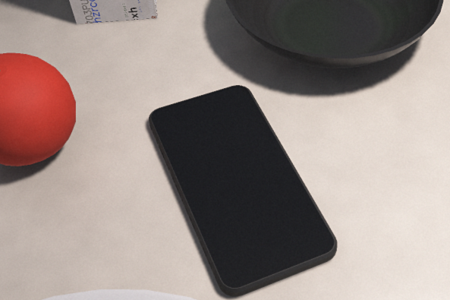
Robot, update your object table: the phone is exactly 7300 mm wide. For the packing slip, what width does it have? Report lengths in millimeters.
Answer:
7300 mm can't be right. It looks like about 72 mm.
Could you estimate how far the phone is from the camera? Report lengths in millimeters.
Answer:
387 mm
